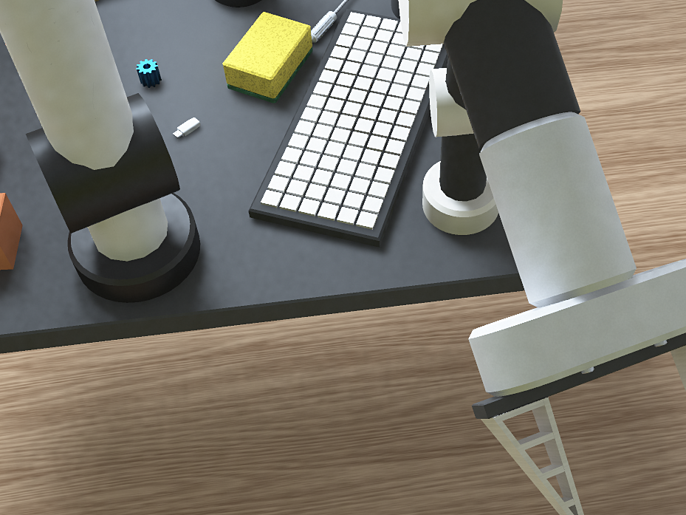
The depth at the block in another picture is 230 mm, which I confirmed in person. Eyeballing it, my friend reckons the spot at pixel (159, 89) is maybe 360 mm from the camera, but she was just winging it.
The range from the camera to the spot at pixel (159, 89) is 1029 mm.
